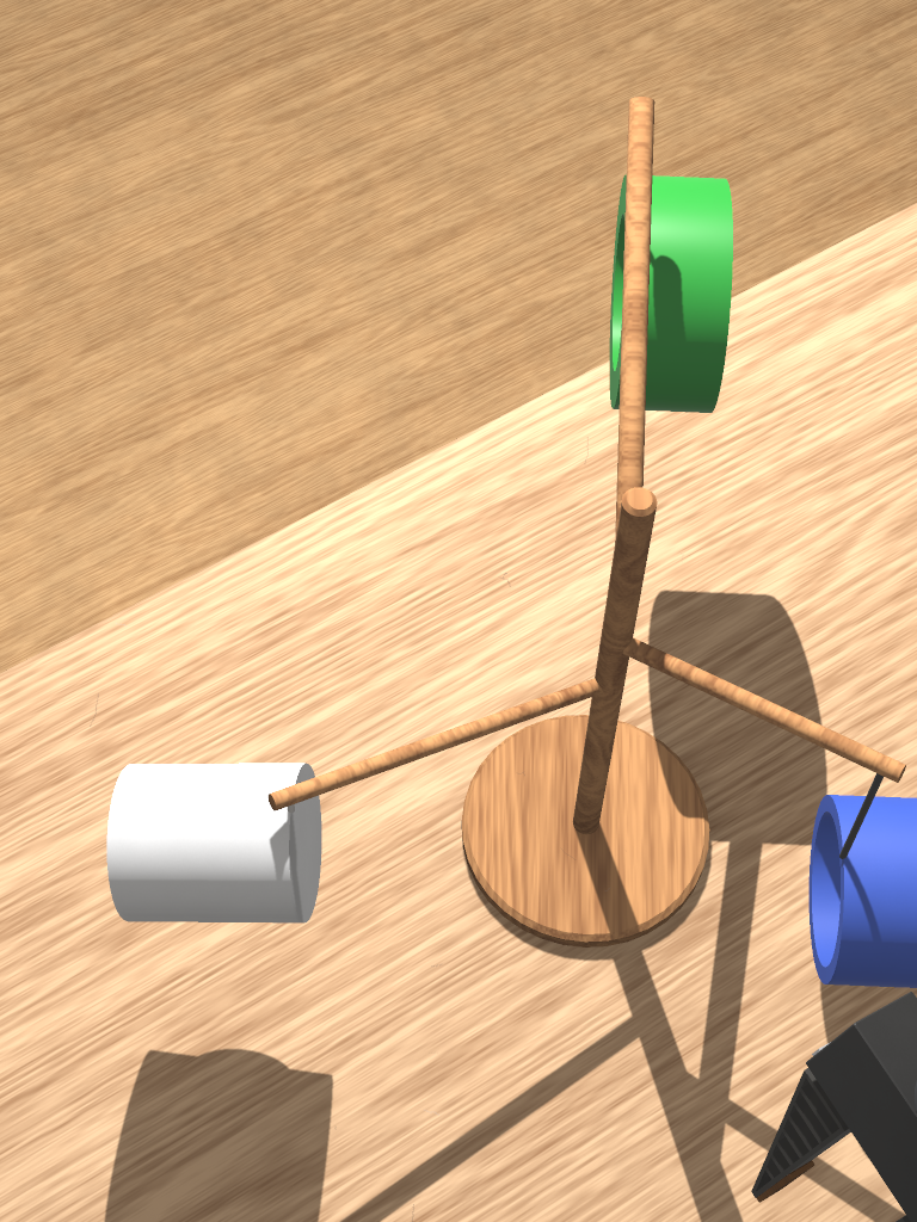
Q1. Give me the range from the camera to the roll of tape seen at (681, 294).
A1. 34.6 inches.

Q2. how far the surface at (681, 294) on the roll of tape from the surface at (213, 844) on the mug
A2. 12.9 inches.

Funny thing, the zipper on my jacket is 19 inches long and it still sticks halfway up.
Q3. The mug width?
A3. 2.8 inches.

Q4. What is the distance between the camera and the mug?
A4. 33 inches.

